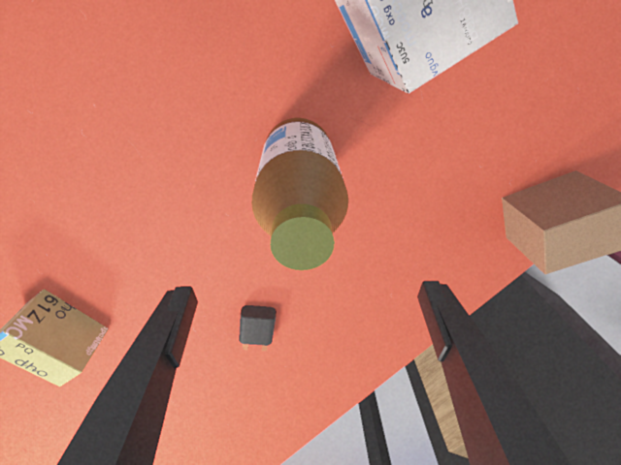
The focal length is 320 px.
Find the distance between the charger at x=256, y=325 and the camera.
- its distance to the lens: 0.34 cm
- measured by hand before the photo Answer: That 0.34 cm doesn't fit this picture. I'd estimate 0.341 metres.
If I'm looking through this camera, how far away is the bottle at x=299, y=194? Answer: 0.157 metres
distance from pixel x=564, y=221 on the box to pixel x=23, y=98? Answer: 0.413 metres
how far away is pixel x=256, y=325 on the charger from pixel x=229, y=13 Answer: 0.278 metres
